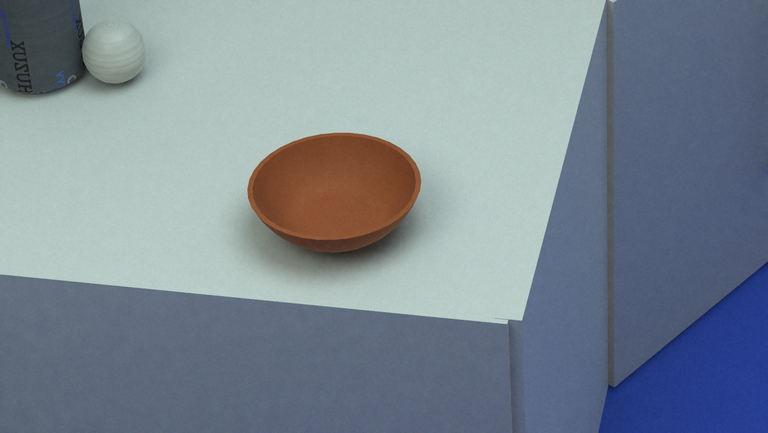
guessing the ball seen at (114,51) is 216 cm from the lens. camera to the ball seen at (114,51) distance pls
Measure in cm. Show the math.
Real span ≈ 3.9 cm
Opposite edges: (91, 28), (136, 73)
Span in the image = √((136 − 91)² + (73 − 28)²) = 64 px
Focal length ≈ 2550 px
Depth = focal length × real span ÷ span in the image = 2550 × 3.9 ÷ 64 = 155.4 cm
